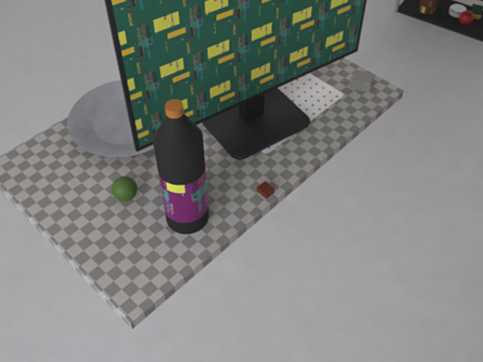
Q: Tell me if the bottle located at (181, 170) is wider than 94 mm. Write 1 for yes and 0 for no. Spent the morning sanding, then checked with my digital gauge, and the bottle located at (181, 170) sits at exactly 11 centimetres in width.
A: 1
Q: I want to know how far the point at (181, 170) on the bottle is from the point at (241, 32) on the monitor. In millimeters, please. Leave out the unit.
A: 416
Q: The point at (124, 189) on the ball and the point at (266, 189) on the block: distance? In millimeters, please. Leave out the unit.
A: 379
